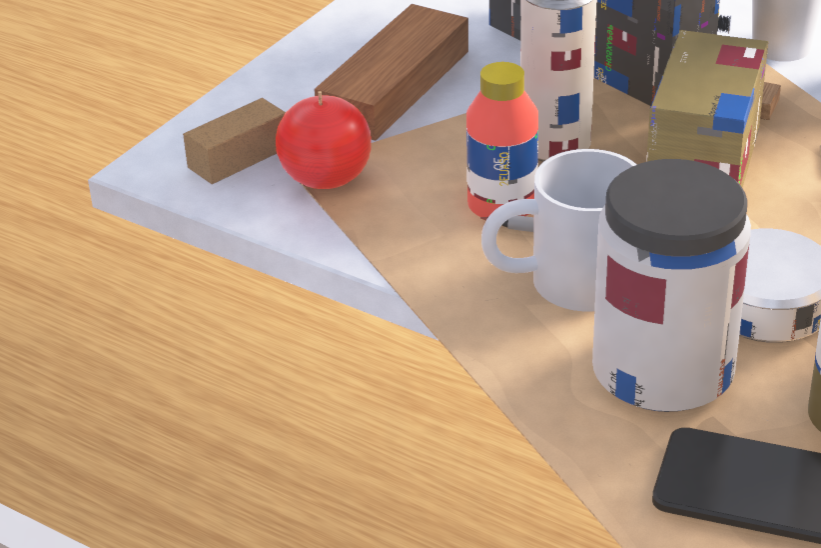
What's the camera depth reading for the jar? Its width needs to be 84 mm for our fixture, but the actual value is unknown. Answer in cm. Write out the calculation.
Actual size ~ 8.6 cm
Edges: (596, 281), (743, 289)
Apparent size = sqrt((743 - 596)**2 + (289 - 281)**2) = 147 px
Focal length ~ 1730 px
Distance = focal length * actual size / apparent size = 1730 * 8.6 / 147 = 101.2 cm
